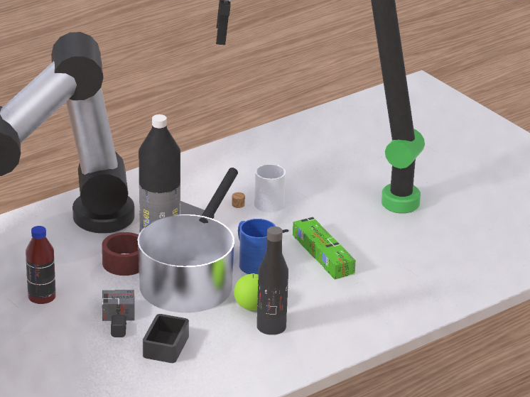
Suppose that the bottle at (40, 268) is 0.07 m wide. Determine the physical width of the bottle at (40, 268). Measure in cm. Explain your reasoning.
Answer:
Real span ≈ 7.0 cm (given)
So the width is 7.0 cm.
